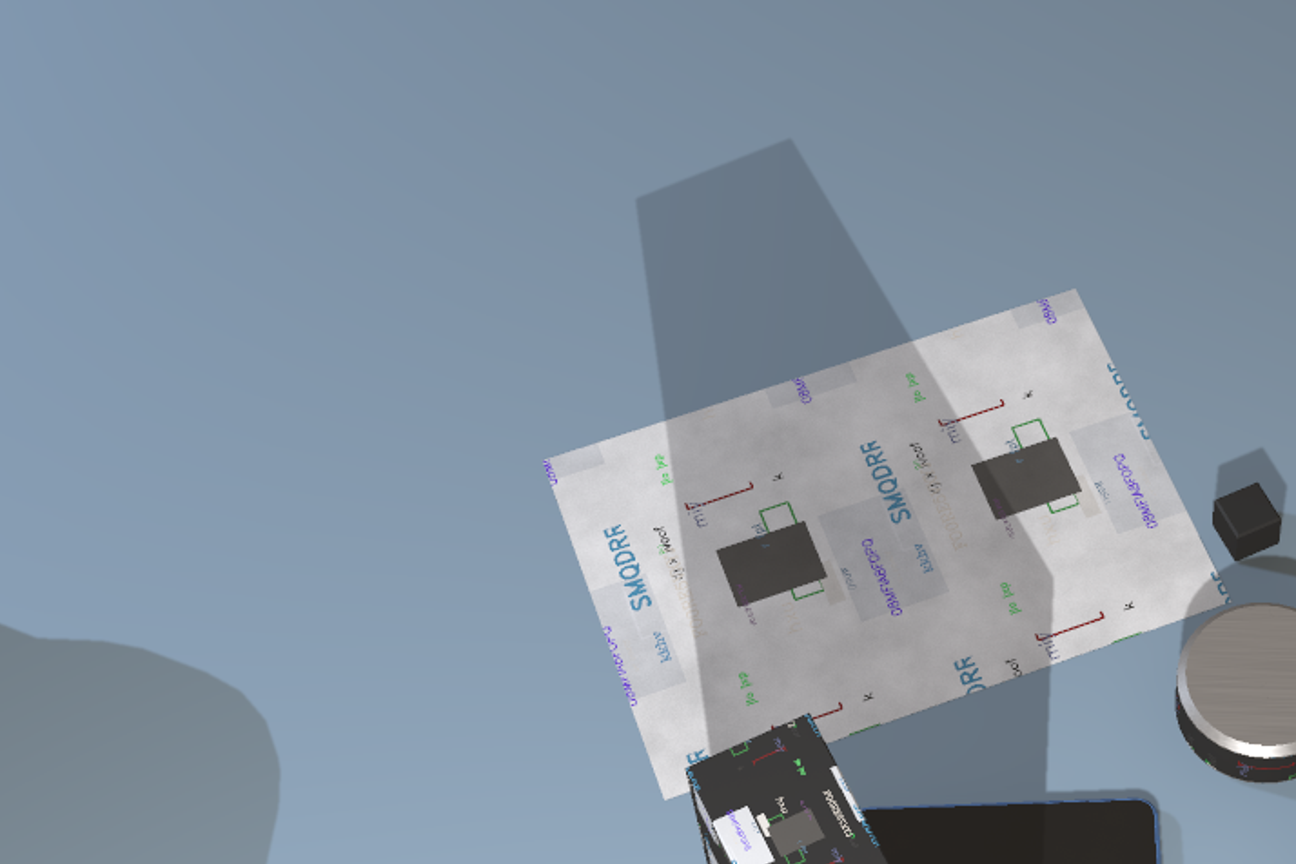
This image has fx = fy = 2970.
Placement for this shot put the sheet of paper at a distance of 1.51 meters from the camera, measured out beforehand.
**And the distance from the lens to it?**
1.51 meters

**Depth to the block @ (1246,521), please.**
1.49 meters

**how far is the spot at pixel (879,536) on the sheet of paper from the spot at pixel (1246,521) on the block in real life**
0.19 meters

